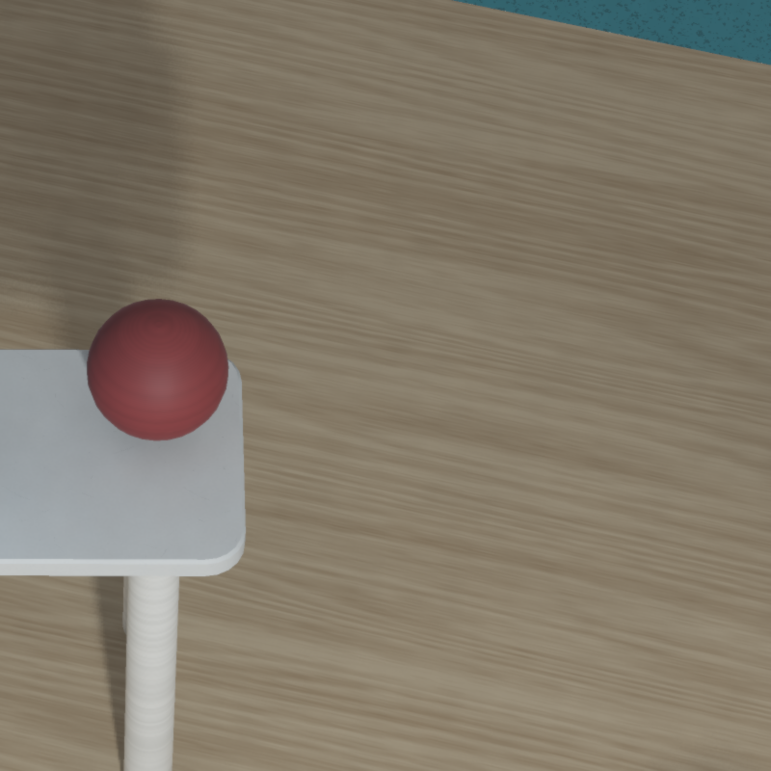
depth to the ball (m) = 1.21
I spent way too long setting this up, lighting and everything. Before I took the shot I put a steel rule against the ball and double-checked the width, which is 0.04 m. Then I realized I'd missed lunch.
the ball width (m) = 0.04
